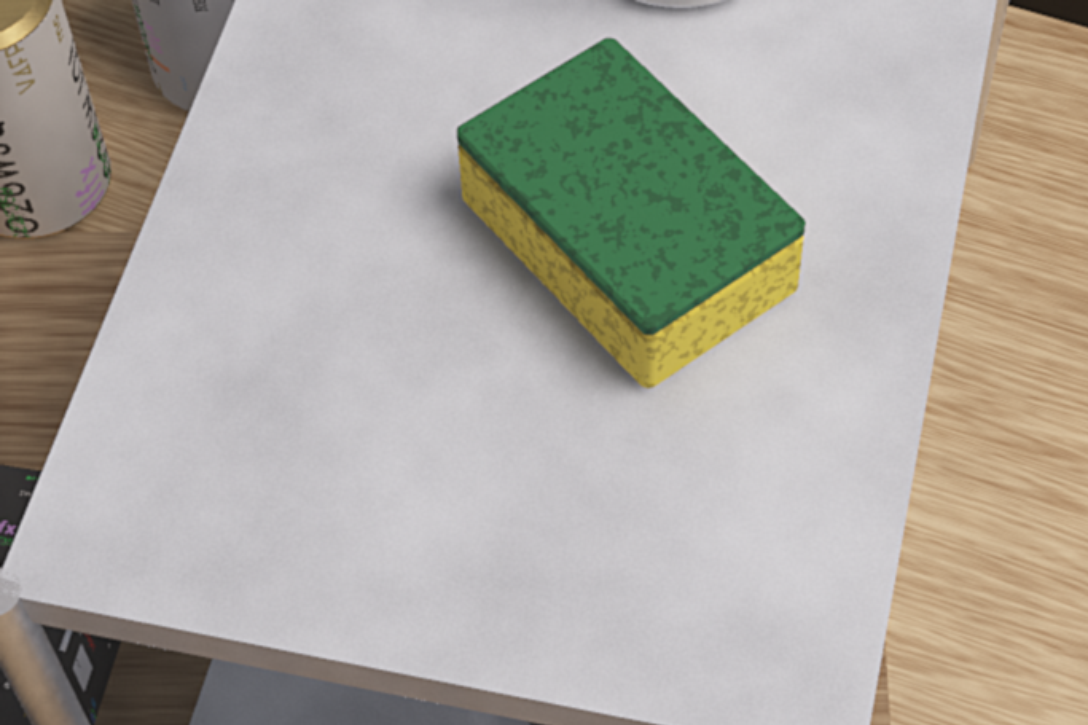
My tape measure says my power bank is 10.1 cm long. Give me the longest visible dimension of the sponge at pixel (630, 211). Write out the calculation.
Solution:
Depth ≈ 65.5 cm
Opposite edges: (519, 90), (744, 326)
Span in the image = √((744 - 519)² + (326 - 90)²) = 326 px
Focal length ≈ 2230 px
Physical span = depth · span in the image / focal length = 65.5 · 326 / 2230 = 9.6 cm
